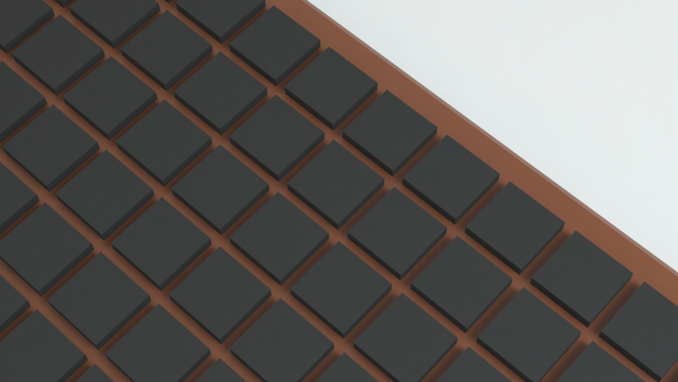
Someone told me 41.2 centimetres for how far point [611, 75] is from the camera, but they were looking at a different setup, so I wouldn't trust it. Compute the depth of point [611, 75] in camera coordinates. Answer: I'd say 32.6 centimetres.
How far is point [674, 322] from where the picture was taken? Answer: I'd estimate 27.4 centimetres.
